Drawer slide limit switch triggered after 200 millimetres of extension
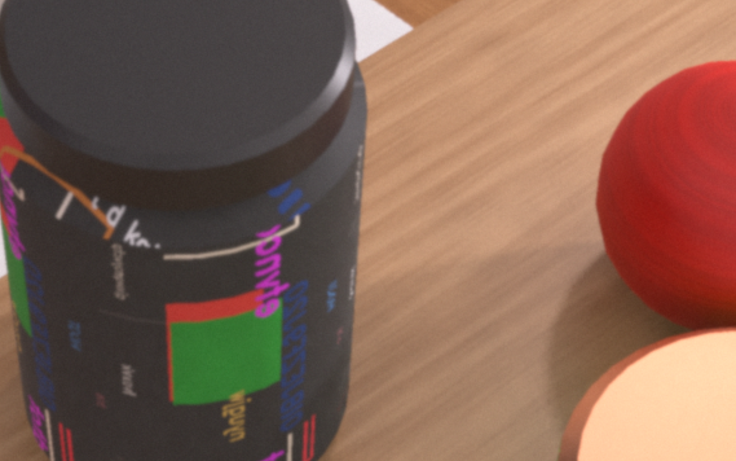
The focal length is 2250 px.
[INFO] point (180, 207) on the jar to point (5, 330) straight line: 124 millimetres
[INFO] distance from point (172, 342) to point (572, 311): 128 millimetres
